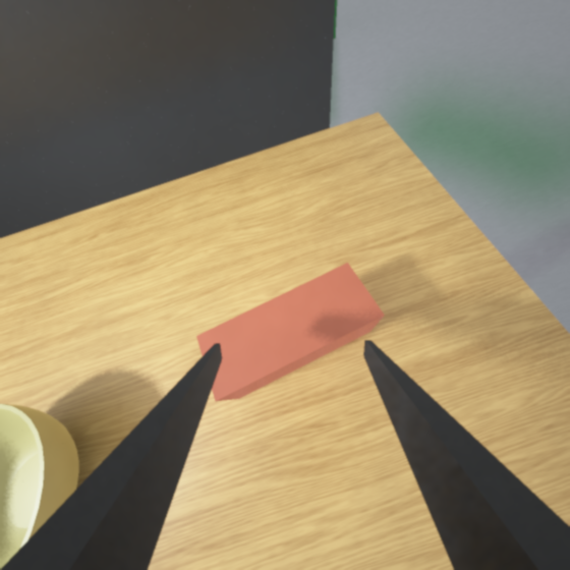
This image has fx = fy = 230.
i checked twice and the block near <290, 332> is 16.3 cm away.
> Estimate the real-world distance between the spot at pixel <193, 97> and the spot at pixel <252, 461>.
52.3 cm
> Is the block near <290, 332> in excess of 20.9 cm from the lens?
No
